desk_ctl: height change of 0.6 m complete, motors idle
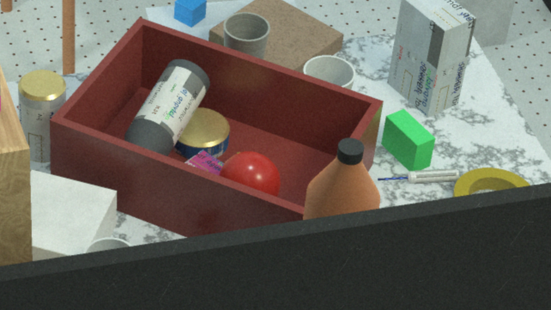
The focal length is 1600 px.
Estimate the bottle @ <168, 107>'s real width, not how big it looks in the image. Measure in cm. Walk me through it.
Depth: about 222.6 cm
Opposite edges: (148, 95), (189, 119)
Size in pixels = sqrt((189 - 148)^2 + (119 - 95)^2) = 48 px
Physical size = depth * size in pixels / focal length = 222.6 * 48 / 1600 = 6.7 cm
